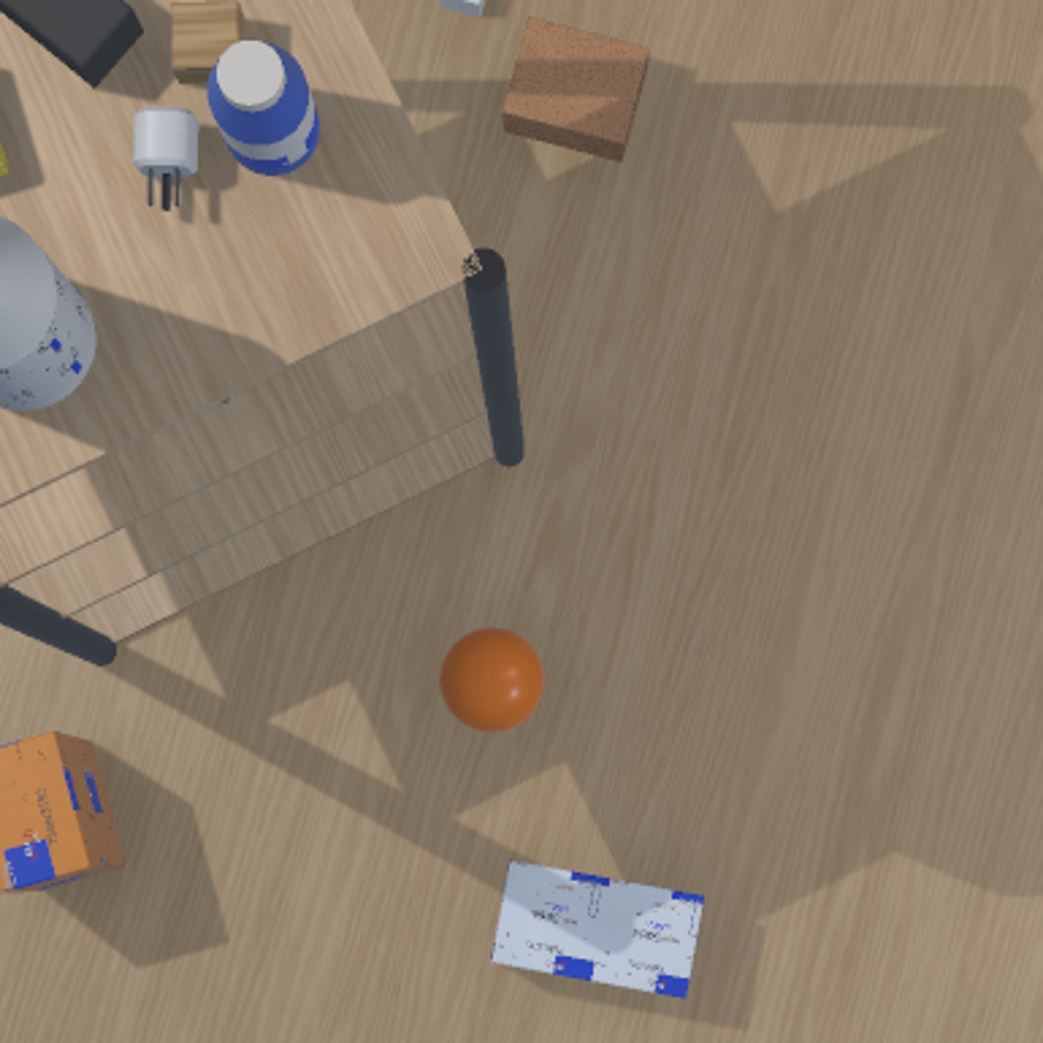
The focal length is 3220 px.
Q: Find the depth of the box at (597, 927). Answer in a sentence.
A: The z-distance from the camera to the box at (597, 927) is 2.13 metres.
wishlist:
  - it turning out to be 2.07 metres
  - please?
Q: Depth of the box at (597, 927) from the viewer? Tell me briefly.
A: The scene depth at the box at (597, 927) is 2.13 metres.
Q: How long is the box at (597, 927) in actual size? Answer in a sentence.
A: The true length of the box at (597, 927), not its pixel size, is 0.13 metres.
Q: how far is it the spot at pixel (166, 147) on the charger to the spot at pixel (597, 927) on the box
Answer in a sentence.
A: The straight-line distance between the spot at pixel (166, 147) on the charger and the spot at pixel (597, 927) on the box is 0.78 metres.
